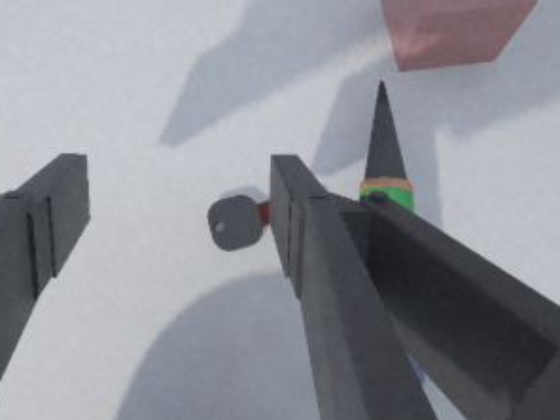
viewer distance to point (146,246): 7 in
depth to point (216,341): 7 in
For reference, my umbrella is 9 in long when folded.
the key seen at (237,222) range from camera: 7 in
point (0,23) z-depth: 8 in
